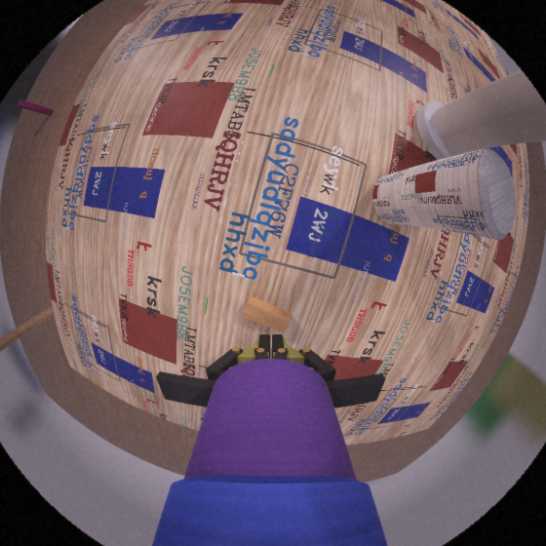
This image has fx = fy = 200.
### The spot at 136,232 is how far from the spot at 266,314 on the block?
About 170 millimeters.

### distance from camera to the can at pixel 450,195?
About 76 millimeters.

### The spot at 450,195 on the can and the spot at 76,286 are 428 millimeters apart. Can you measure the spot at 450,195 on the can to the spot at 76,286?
428 millimeters.

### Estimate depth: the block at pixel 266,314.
About 194 millimeters.

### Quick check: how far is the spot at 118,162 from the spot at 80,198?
About 85 millimeters.

